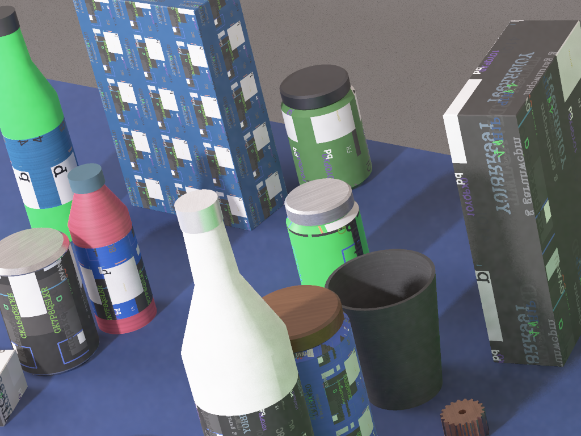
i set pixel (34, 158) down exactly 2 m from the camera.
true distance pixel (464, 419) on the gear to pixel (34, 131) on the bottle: 0.54 m
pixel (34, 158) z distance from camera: 2 m
